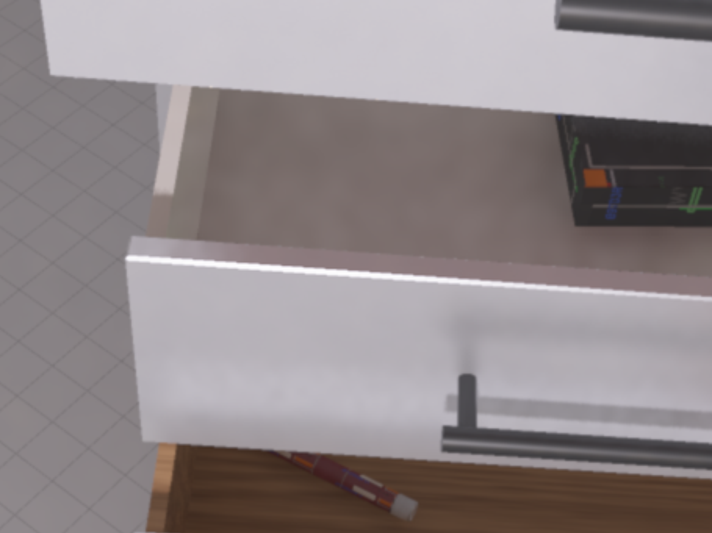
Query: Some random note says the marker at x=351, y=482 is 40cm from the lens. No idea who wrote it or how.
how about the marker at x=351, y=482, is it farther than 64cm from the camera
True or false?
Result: True
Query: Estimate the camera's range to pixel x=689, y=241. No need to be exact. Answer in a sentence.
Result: It's 76cm away.
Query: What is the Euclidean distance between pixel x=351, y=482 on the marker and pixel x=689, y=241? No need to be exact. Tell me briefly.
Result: Just about 22cm.
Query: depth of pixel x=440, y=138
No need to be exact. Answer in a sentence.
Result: It's 80cm away.
